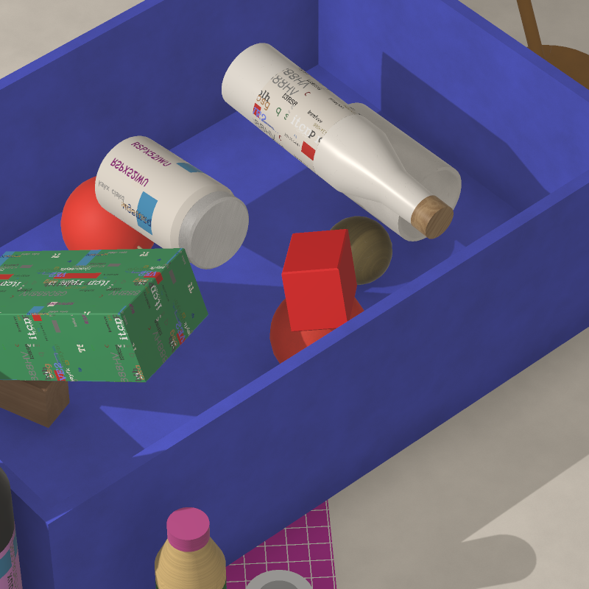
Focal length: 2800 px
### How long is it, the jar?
approx. 0.13 meters

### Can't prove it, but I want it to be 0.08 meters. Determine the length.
approx. 0.13 meters

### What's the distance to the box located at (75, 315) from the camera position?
approx. 2.09 meters

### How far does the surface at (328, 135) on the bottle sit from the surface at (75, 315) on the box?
approx. 0.28 meters

